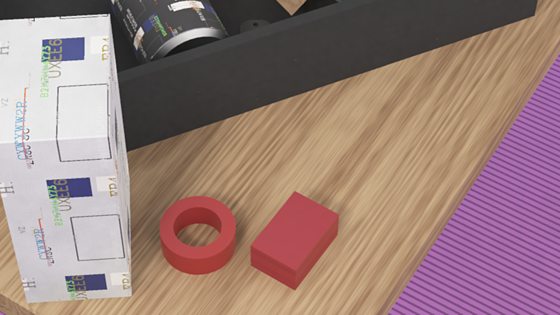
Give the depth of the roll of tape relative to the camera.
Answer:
Roughly 0.881 m
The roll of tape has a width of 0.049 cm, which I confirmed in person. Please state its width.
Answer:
It looks closer to 0.049 m, so I'd double-check that 0.049 cm.
